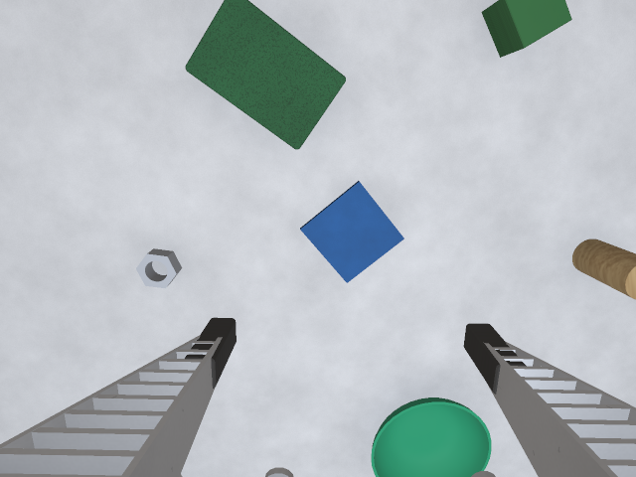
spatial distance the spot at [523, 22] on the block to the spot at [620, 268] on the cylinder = 22.3 cm
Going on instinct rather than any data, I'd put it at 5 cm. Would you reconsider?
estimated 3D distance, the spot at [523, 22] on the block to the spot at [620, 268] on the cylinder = 22.3 cm
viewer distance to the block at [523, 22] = 29.6 cm
